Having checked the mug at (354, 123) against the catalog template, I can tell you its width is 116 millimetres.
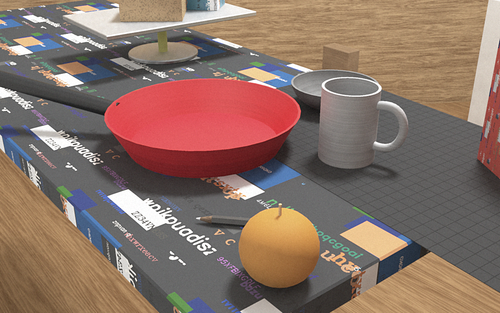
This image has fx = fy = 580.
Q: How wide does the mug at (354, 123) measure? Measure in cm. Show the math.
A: True size = 11.6 cm (as stated)
No estimate is needed, so the answer is 11.6 cm.
